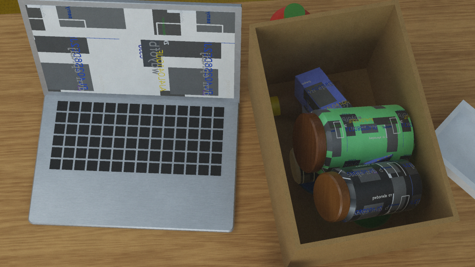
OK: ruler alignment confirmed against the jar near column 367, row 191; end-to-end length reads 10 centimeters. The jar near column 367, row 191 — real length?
10 centimeters

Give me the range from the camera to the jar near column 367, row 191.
61.4 centimeters

